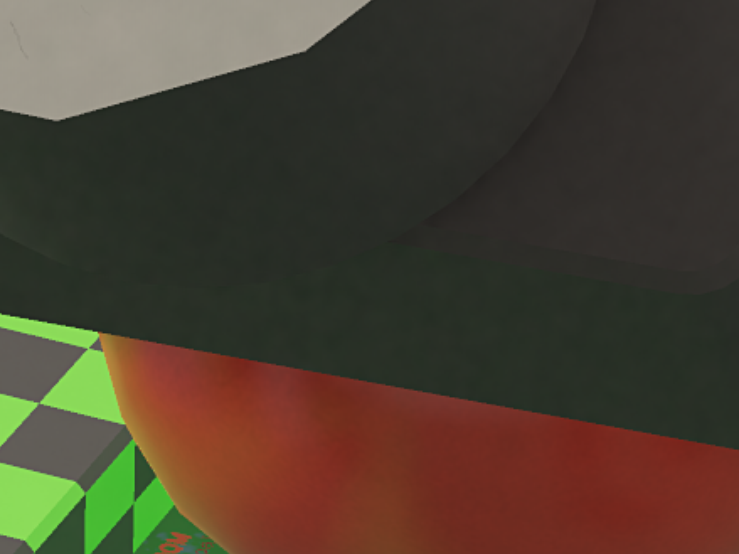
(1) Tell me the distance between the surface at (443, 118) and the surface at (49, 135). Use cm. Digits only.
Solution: 3.7
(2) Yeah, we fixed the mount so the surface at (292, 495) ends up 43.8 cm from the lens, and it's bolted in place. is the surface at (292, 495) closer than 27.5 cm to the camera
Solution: no
